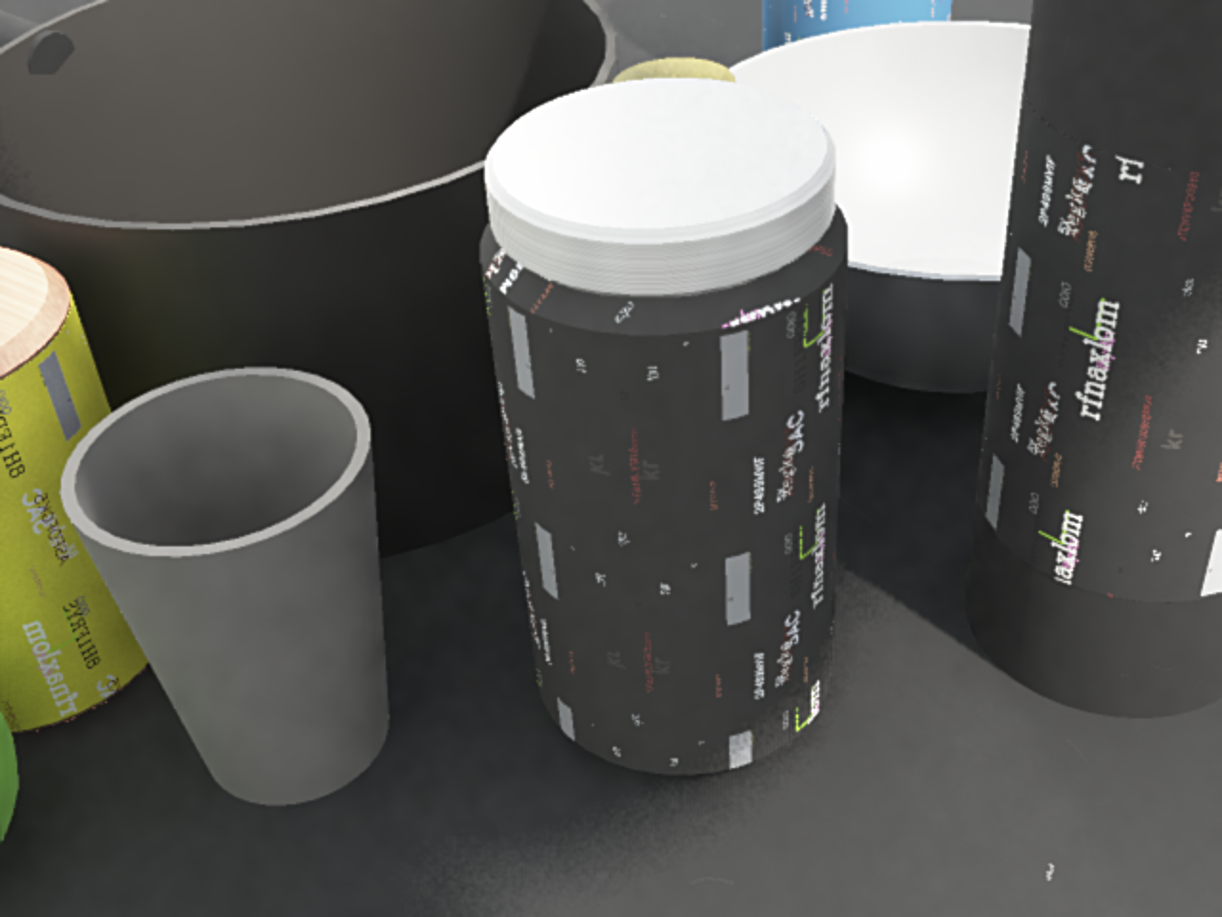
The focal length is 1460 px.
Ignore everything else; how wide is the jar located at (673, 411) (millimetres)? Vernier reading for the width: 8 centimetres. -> 80 millimetres
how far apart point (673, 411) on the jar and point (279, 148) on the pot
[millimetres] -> 346 millimetres
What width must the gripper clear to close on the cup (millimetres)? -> 65 millimetres
